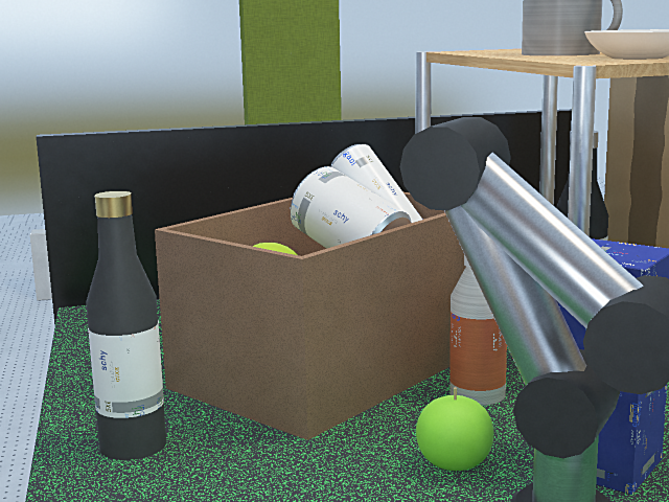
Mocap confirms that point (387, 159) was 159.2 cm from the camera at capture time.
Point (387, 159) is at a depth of 159.2 cm.
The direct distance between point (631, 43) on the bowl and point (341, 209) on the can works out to 38.8 cm.
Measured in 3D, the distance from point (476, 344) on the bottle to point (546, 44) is 43.8 cm.
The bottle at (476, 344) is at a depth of 105.3 cm.
